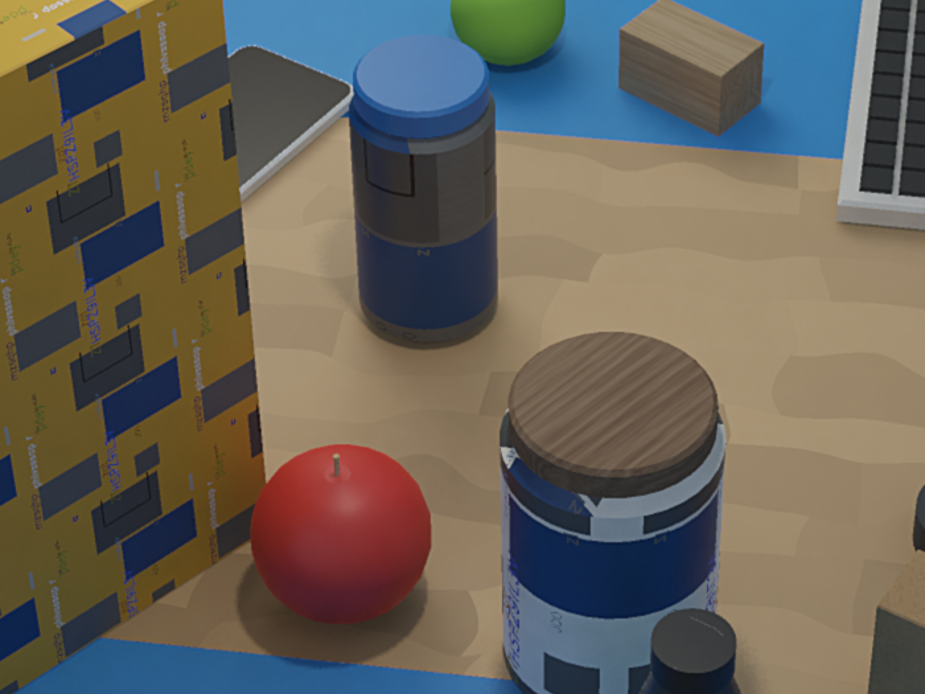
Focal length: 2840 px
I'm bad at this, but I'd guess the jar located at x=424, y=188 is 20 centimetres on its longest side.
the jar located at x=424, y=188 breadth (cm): 6
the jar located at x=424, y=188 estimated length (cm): 14
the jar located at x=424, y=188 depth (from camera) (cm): 125
